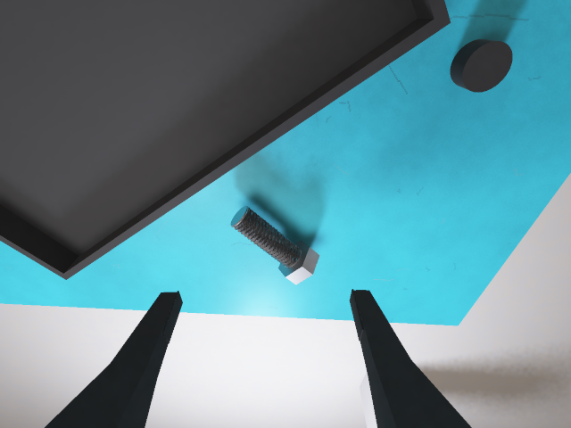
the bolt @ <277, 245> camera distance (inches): 6.7
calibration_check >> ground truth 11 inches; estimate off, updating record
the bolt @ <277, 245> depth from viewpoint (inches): 11
